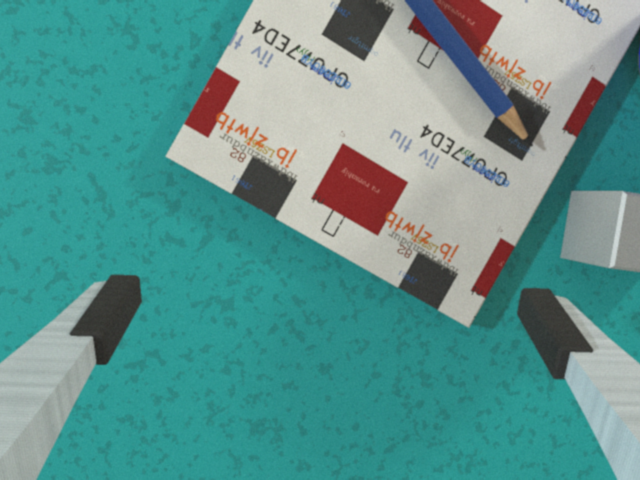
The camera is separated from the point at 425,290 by 25.8 centimetres.
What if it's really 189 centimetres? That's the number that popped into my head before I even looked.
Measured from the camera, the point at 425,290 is 25.8 centimetres away.
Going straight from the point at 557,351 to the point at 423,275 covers 14.8 centimetres.
